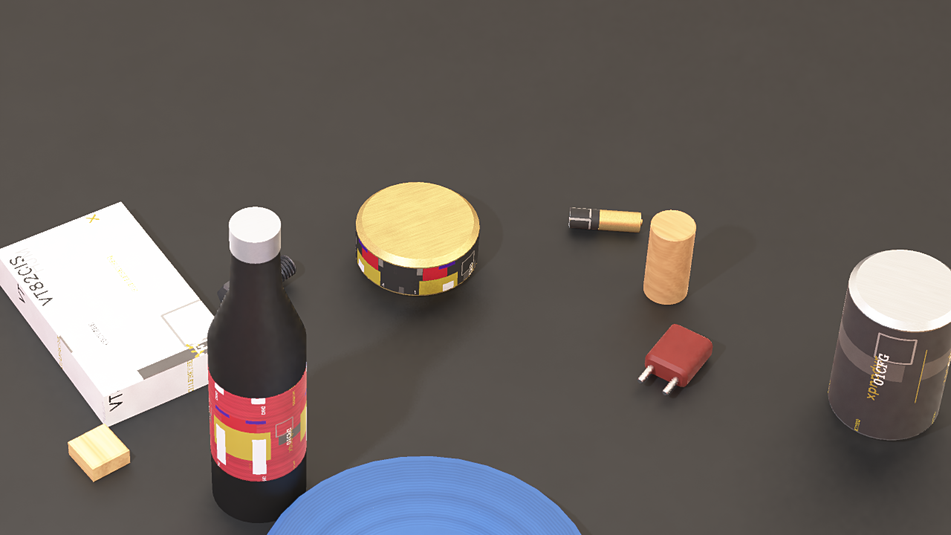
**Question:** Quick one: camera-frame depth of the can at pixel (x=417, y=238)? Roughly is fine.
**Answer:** 191 centimetres

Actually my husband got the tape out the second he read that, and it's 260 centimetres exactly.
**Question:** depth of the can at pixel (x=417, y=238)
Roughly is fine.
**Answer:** 260 centimetres

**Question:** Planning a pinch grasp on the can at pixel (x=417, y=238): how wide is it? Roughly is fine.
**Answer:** 11 centimetres

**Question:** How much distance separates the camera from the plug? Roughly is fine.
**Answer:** 254 centimetres

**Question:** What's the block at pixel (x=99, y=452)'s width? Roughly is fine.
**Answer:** 4 centimetres

